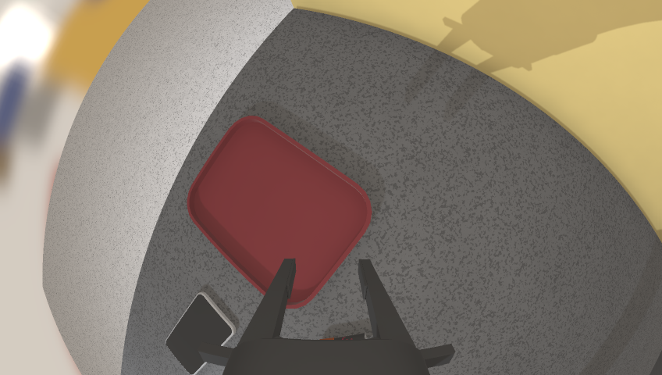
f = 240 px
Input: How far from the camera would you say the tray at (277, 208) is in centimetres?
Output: Roughly 25.7 centimeters.
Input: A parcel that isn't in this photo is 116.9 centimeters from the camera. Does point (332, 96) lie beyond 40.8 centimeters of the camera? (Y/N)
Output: N.
